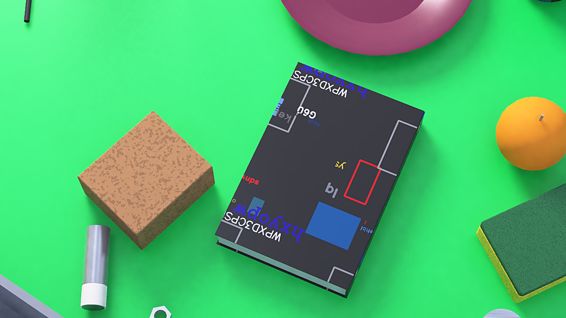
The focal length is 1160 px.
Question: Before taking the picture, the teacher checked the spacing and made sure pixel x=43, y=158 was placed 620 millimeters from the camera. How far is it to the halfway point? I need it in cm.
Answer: 31 centimeters.

